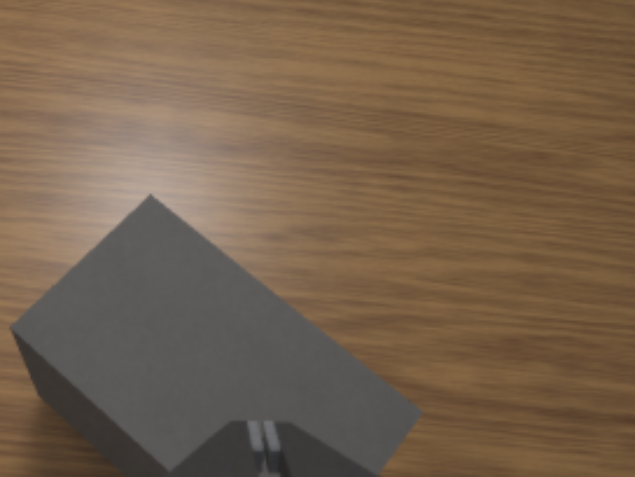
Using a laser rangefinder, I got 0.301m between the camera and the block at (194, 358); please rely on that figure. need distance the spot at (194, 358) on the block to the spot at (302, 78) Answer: 0.277m
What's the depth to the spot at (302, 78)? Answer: 0.523m
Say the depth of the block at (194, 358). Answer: 0.301m
